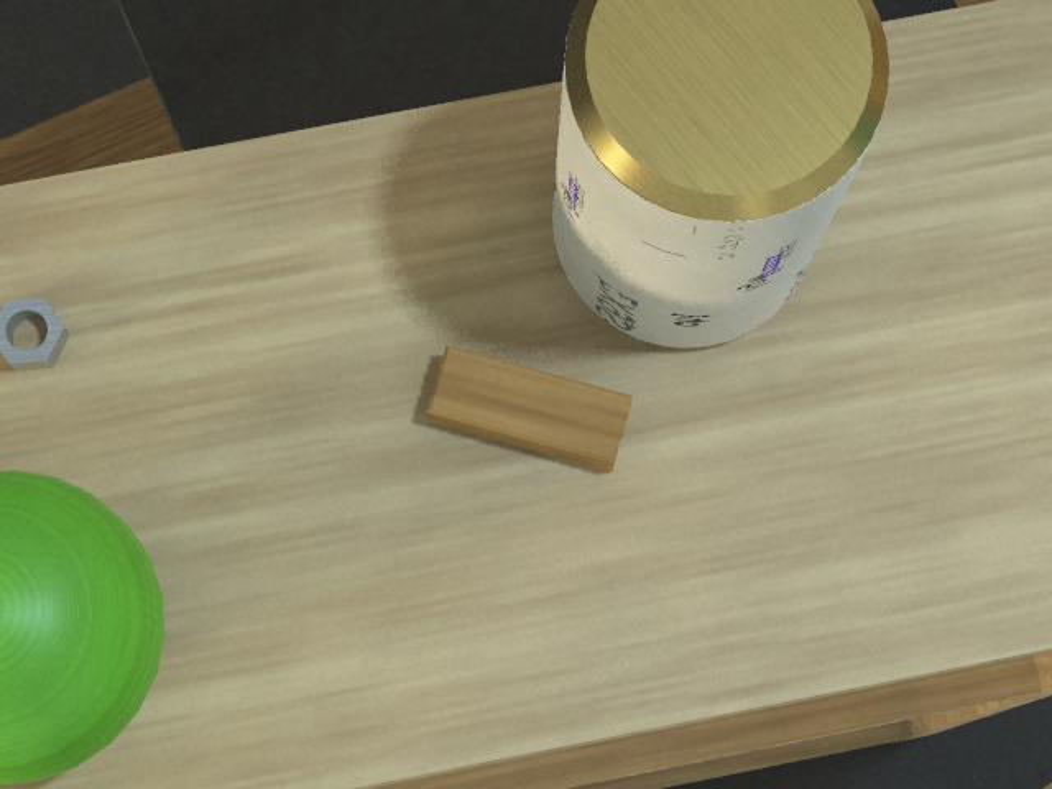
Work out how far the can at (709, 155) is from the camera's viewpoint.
Approximately 45.9 cm.

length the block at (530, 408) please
Approximately 4.7 cm.

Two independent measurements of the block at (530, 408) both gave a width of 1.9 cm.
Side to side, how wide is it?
1.9 cm.

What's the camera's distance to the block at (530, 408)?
Approximately 57.4 cm.

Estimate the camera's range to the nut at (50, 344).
Approximately 58 cm.

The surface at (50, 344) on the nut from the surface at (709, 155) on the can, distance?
Approximately 19.5 cm.

